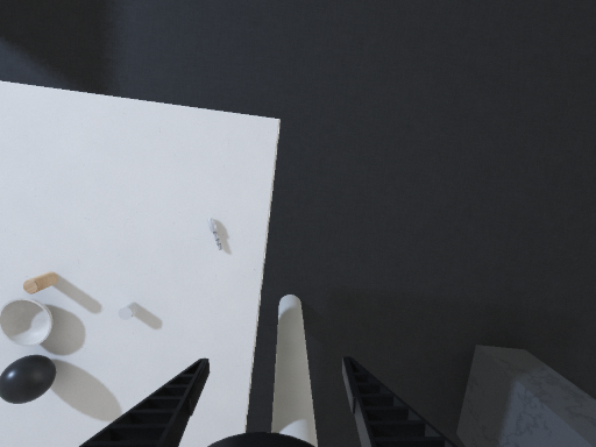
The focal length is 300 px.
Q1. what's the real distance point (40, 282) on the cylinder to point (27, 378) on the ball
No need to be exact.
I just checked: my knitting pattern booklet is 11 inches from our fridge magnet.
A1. 6 inches.

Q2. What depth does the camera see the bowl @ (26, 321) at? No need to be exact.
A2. 19 inches.

